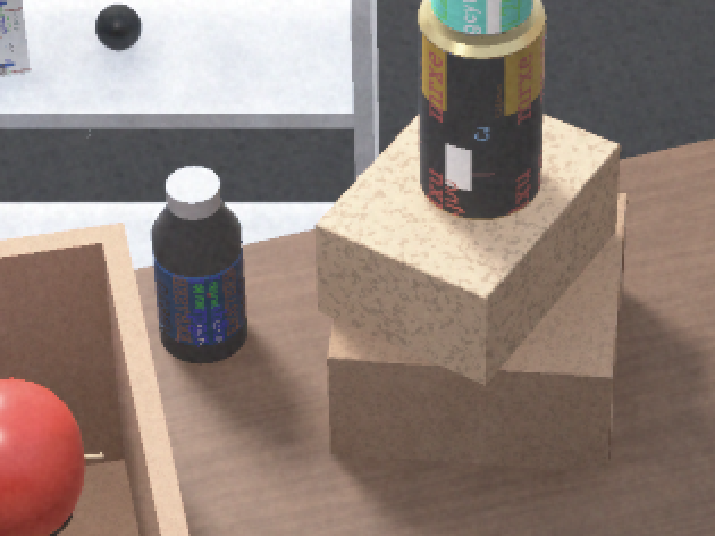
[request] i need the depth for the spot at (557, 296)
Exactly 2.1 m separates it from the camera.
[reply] 2.1 m
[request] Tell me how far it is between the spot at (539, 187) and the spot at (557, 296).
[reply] Around 0.08 m
